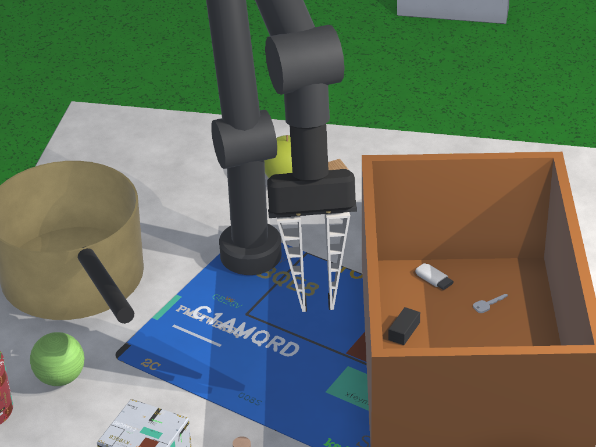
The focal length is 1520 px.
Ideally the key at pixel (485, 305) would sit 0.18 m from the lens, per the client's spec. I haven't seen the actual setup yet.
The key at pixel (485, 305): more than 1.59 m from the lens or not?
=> yes
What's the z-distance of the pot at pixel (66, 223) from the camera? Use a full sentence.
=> The pot at pixel (66, 223) has a depth from the camera of 2.13 m.
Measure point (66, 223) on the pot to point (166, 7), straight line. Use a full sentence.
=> From point (66, 223) on the pot to point (166, 7) it is 2.14 m.
